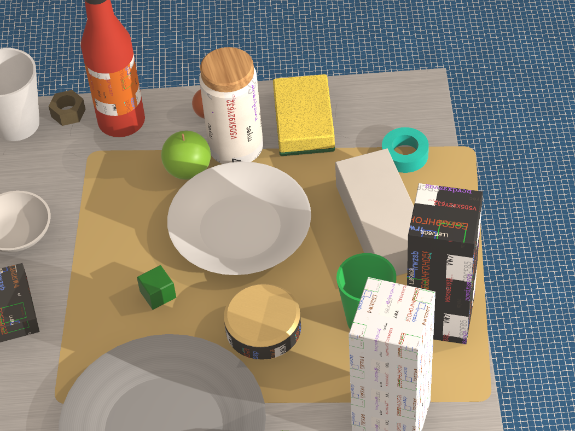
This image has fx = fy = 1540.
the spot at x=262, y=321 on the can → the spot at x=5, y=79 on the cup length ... 0.49 m
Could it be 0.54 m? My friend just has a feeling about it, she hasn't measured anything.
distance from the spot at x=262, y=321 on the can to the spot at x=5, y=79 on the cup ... 0.49 m
